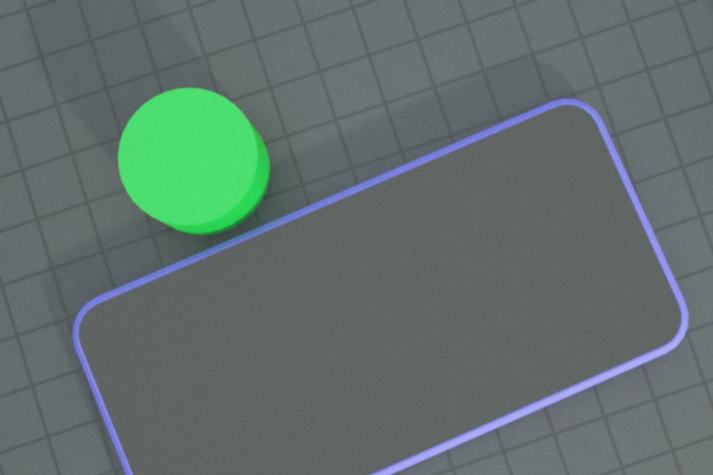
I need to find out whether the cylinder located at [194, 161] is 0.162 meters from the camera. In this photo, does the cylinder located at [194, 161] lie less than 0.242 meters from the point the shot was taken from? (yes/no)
no
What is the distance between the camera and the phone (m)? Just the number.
0.319
